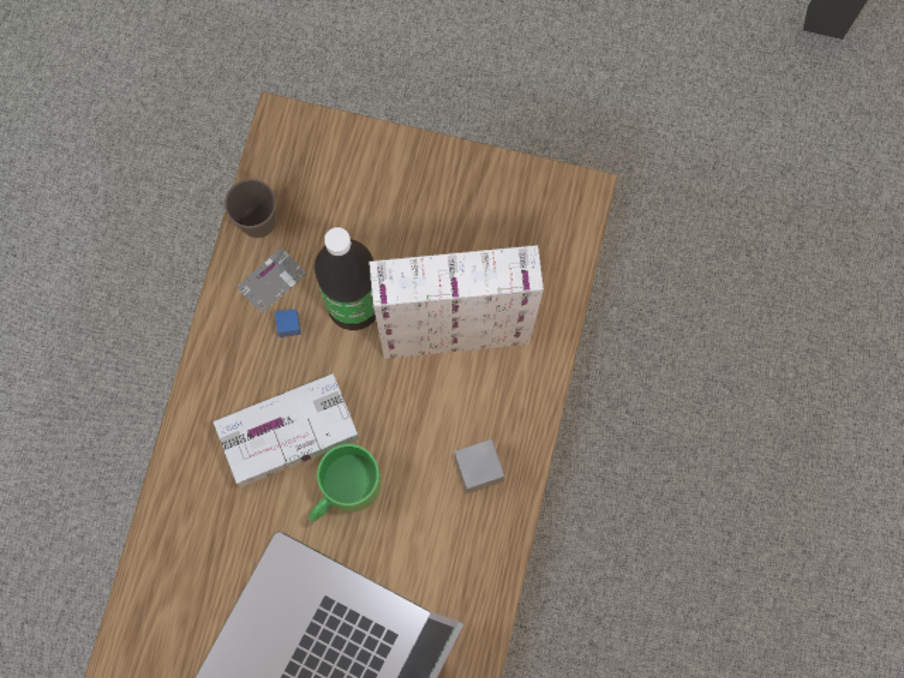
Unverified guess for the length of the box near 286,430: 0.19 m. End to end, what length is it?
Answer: 0.17 m.
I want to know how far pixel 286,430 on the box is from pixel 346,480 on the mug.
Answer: 0.11 m.
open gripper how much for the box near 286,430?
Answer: 0.09 m.
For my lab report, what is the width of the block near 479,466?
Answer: 0.05 m.
